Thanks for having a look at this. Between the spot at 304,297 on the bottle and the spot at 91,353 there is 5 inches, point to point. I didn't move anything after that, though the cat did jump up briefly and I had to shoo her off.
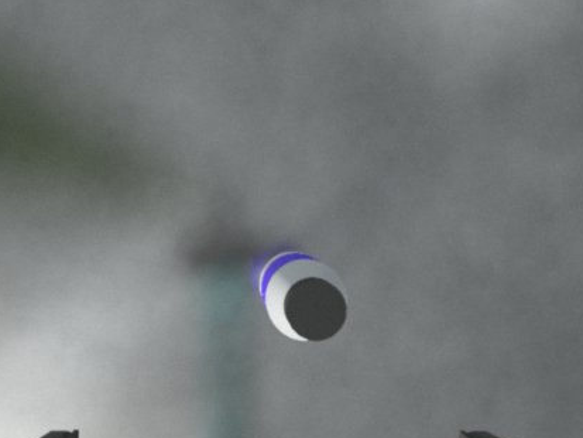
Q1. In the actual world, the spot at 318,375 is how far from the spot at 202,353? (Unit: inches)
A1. ~2.4 inches

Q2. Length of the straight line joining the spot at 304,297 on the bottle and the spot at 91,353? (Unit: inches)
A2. 5 inches

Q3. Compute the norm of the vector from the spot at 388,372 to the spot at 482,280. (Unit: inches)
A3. ~2.6 inches

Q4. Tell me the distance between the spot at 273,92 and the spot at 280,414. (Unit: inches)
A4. ~6.4 inches

